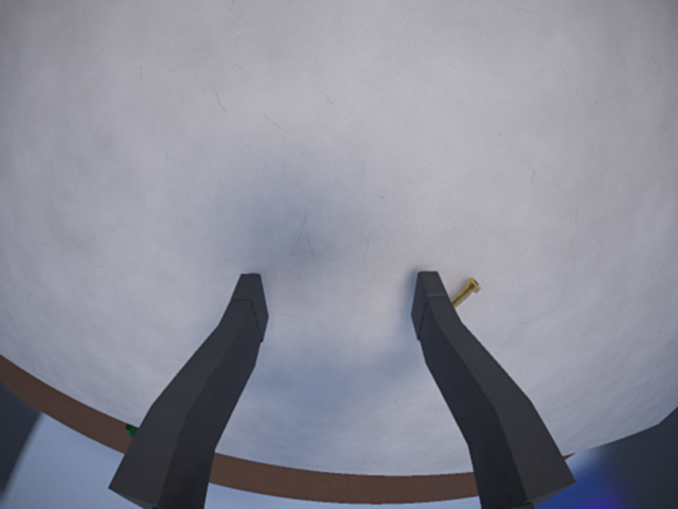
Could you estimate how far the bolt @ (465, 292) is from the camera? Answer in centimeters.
14 centimeters
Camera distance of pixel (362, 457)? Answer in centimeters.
26.1 centimeters
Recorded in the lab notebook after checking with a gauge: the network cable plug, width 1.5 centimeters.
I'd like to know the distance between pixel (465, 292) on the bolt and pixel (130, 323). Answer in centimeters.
19.7 centimeters
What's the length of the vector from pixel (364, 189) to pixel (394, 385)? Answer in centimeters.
13.4 centimeters
